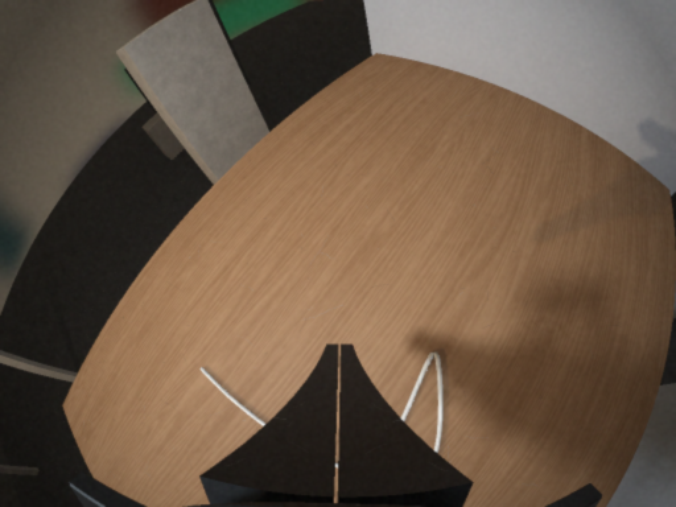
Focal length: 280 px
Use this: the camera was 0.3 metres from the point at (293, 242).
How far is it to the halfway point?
0.15 metres.

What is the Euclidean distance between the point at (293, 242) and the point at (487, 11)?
0.464 metres.

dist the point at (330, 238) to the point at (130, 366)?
0.311 metres.

